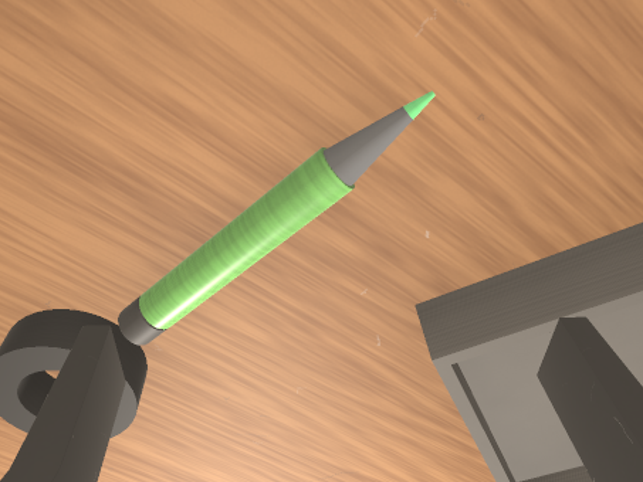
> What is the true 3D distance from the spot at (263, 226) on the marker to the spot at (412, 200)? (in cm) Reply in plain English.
The segment joining the spot at (263, 226) on the marker and the spot at (412, 200) has a length of 5 centimetres.
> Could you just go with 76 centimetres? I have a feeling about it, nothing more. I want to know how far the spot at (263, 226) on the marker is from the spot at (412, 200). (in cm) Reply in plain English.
Between the spot at (263, 226) on the marker and the spot at (412, 200), the distance is 5 centimetres.
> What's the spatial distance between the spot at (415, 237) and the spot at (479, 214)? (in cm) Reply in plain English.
The straight-line distance between the spot at (415, 237) and the spot at (479, 214) is 2.2 centimetres.
